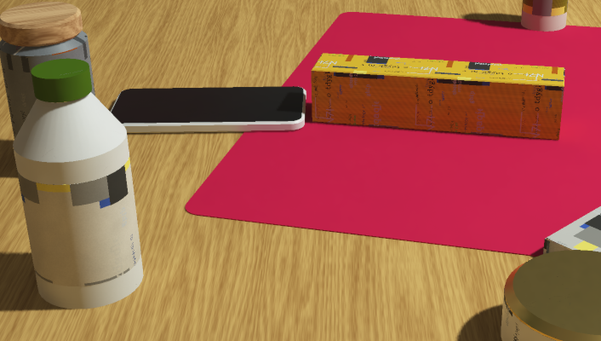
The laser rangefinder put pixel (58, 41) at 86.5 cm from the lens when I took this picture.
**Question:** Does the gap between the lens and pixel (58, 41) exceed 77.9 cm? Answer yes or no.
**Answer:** yes

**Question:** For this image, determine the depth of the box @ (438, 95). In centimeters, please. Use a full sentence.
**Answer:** Relative to the camera, the box @ (438, 95) sits at a depth of 96.2 cm.

